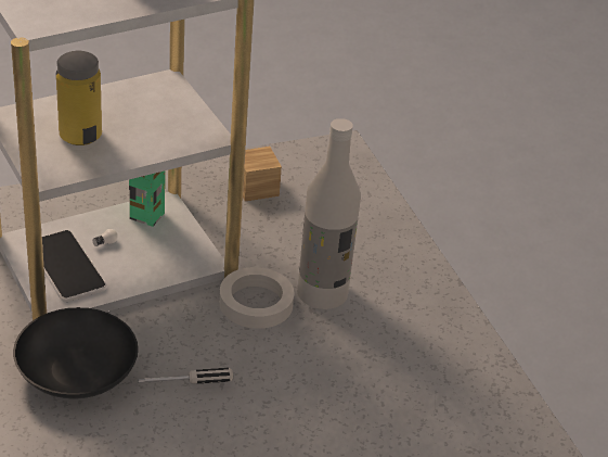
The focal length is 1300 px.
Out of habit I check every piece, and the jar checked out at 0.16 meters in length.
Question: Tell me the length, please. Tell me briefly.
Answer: 0.16 meters.

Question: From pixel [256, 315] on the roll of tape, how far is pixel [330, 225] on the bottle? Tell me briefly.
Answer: Straight line: 0.21 meters.

